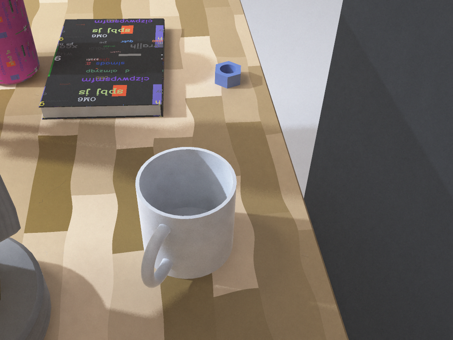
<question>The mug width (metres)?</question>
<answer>0.077 m</answer>
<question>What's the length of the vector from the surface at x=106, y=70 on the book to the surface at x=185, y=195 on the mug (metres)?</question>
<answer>0.237 m</answer>
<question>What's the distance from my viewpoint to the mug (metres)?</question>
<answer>0.485 m</answer>
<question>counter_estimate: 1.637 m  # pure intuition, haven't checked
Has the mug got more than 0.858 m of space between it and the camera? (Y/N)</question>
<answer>N</answer>
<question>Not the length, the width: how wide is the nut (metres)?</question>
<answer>0.031 m</answer>
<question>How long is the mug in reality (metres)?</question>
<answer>0.113 m</answer>
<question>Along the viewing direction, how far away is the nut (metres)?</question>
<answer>0.64 m</answer>
